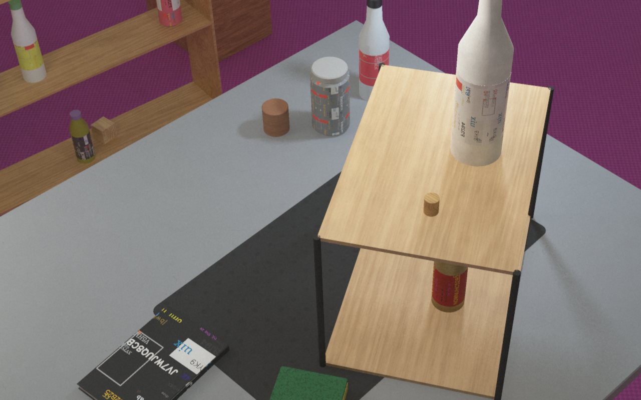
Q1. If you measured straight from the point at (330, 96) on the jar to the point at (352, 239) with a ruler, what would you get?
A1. 0.59 m

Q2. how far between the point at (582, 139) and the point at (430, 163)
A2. 2 m

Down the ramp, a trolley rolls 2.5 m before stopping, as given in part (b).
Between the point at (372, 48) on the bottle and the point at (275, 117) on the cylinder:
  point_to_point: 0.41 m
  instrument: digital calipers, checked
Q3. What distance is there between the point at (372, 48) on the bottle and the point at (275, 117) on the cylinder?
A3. 0.41 m

